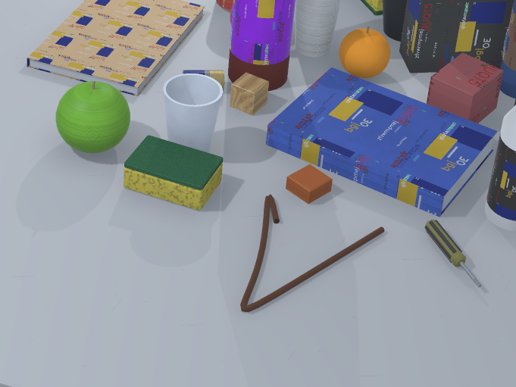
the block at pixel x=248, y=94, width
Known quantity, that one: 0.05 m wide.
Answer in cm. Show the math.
Real size ~ 5.0 cm (from the question)
So the width is 5.0 cm.
